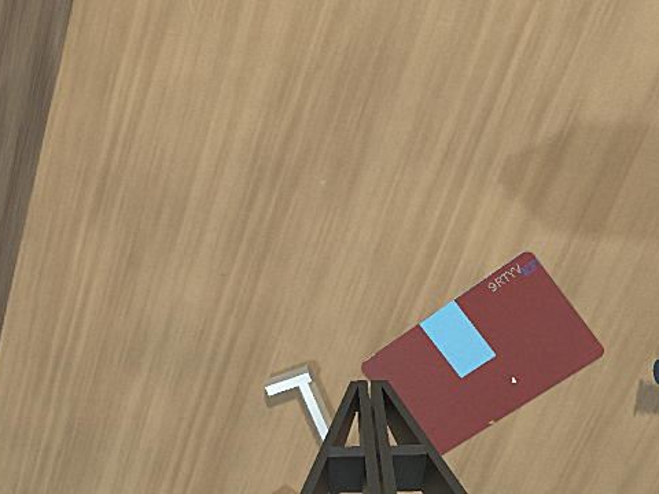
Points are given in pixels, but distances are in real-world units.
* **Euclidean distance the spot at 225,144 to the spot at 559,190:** 13.4 cm.
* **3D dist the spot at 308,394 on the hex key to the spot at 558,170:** 13.6 cm.
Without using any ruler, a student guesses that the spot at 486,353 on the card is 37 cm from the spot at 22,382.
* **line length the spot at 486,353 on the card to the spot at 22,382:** 21.4 cm.
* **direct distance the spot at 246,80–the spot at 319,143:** 3.8 cm.
